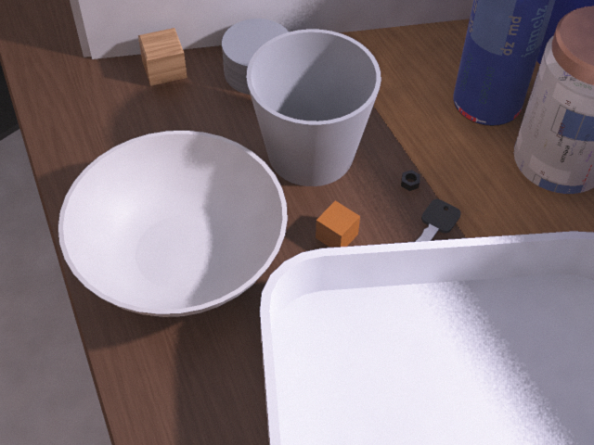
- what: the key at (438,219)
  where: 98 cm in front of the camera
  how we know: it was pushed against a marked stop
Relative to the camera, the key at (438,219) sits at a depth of 98 cm.
